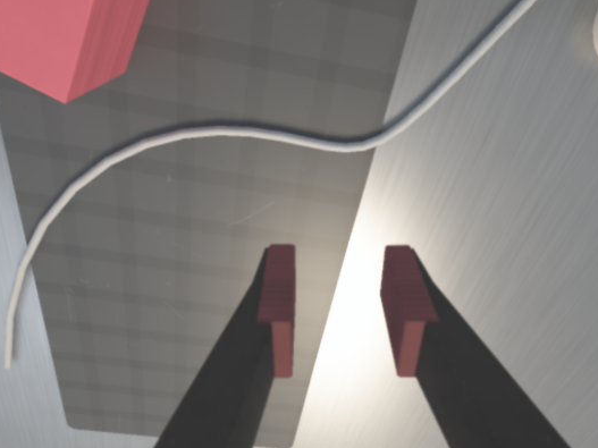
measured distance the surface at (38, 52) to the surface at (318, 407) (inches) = 12.6
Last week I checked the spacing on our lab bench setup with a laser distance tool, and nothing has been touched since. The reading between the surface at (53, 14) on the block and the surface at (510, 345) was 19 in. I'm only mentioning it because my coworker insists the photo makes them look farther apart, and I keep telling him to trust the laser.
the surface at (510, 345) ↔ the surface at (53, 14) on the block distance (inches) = 19
